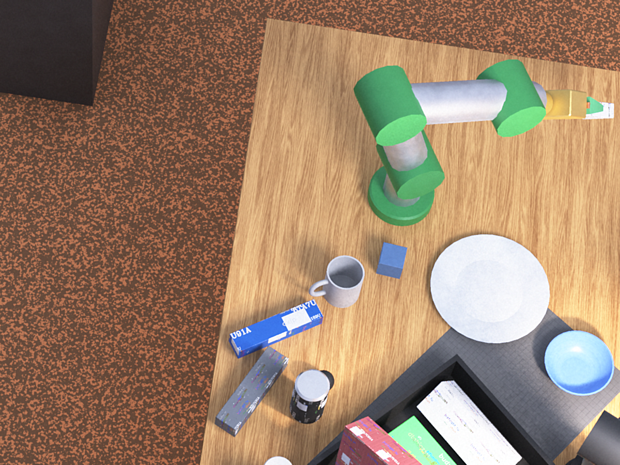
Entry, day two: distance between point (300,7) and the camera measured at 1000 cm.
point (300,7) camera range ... 1000 cm
